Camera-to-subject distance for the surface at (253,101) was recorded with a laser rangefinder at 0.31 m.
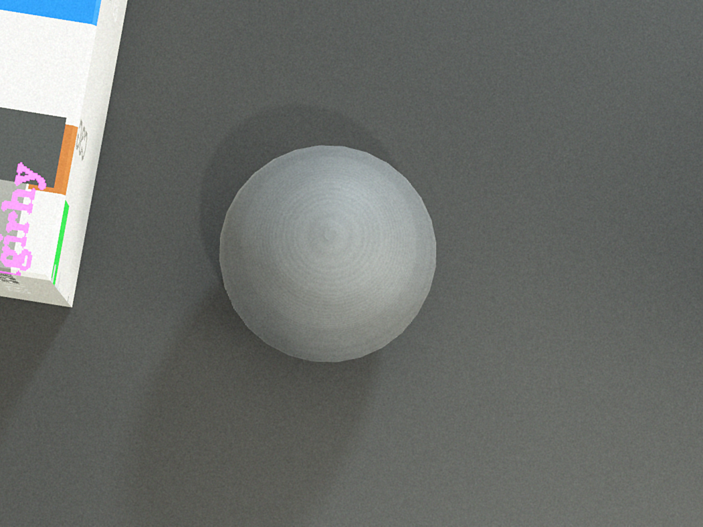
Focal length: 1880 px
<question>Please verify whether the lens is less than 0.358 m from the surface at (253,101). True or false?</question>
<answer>true</answer>
